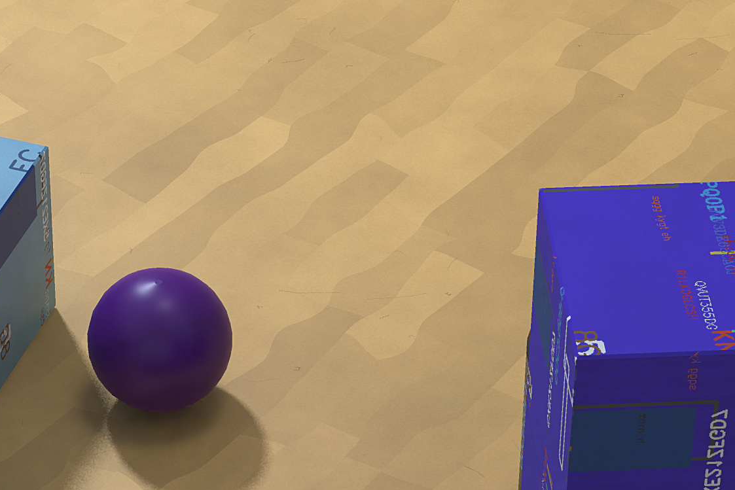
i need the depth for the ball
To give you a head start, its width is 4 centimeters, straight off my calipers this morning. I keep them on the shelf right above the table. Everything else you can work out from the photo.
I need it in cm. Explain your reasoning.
Real span ≈ 4.0 cm (as stated)
Endpoints: (99, 302), (220, 377)
Span in pixels = sqrt((220 - 99)^2 + (377 - 302)^2) = 142 px
Focal length ≈ 3420 px
Depth = focal length * real span / span in pixels = 3420 * 4.0 / 142 = 96.3 cm
